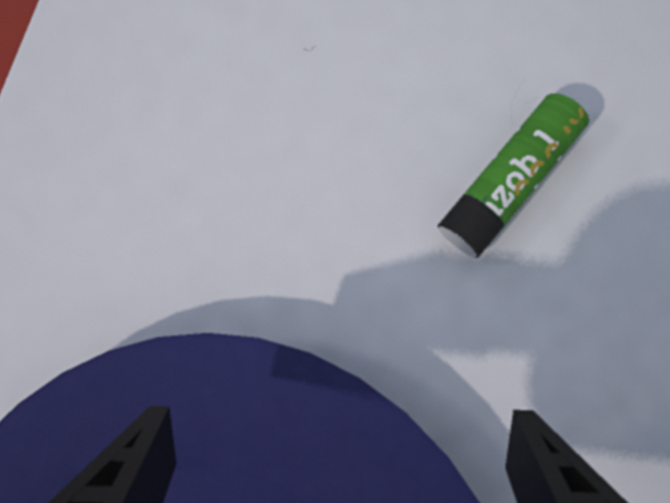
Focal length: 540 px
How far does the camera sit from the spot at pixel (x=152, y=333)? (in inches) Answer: 6.4 inches
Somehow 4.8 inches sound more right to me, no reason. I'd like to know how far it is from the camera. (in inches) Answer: 6.4 inches
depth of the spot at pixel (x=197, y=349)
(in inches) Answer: 5.7 inches
